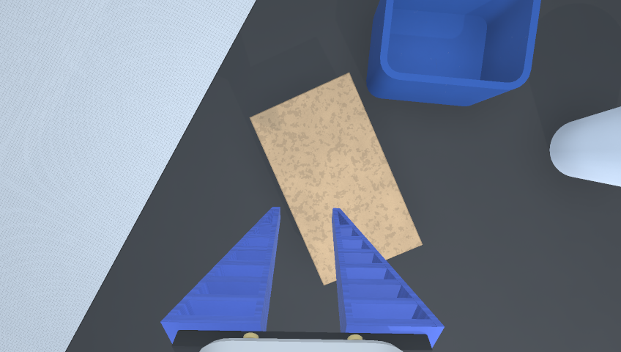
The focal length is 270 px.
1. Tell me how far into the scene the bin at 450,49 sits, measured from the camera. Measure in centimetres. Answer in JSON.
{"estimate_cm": 25.4}
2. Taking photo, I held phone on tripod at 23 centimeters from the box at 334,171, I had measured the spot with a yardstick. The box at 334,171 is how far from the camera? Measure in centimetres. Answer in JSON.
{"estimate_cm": 23}
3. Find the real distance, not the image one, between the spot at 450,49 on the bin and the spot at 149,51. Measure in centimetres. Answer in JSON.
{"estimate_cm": 139.4}
